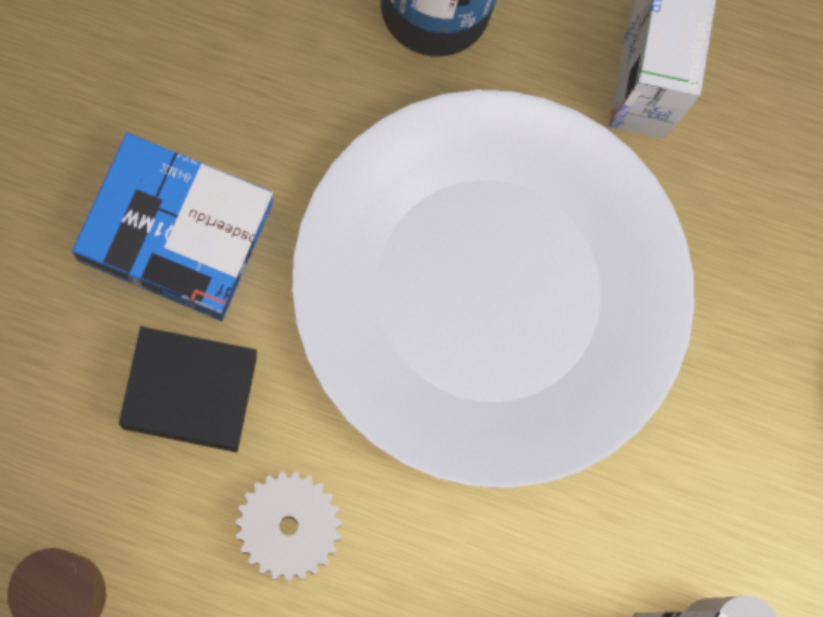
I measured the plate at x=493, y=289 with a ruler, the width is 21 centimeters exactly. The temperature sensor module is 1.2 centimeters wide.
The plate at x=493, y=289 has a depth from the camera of 93.6 centimeters.
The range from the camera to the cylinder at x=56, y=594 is 83.4 centimeters.
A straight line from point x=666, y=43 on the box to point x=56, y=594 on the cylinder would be 40.8 centimeters long.
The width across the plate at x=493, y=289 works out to 21 centimeters.
